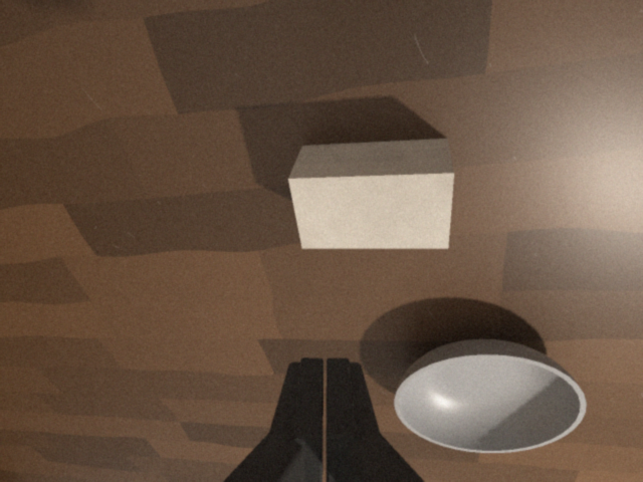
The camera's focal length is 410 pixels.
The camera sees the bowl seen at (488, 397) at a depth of 29 cm.
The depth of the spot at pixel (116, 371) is 35 cm.
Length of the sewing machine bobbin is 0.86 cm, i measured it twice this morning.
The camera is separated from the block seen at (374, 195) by 17 cm.
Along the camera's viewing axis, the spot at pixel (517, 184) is 19 cm out.
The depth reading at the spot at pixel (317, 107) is 18 cm.
